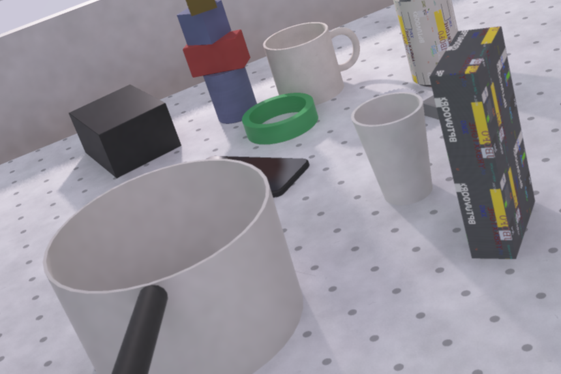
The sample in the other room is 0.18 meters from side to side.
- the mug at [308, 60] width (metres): 0.126
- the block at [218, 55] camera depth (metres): 1.145
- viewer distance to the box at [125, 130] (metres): 1.119
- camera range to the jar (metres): 1.052
